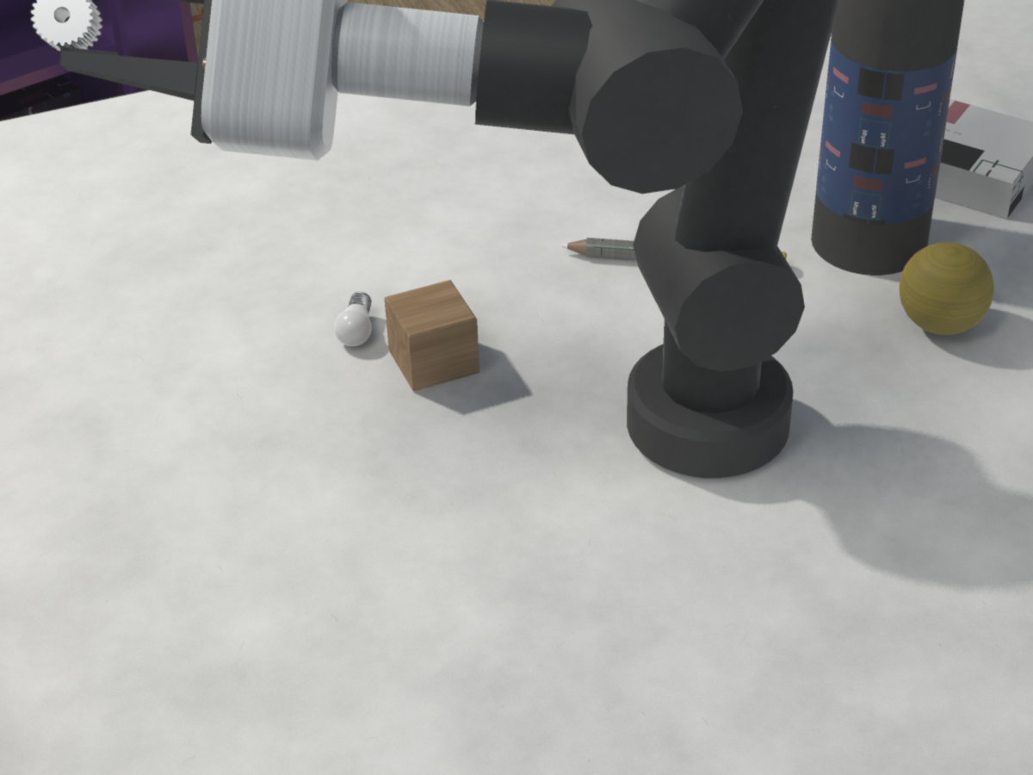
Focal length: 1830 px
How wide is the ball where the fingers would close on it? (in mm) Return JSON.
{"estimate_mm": 55}
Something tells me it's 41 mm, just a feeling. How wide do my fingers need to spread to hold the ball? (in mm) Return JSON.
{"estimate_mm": 55}
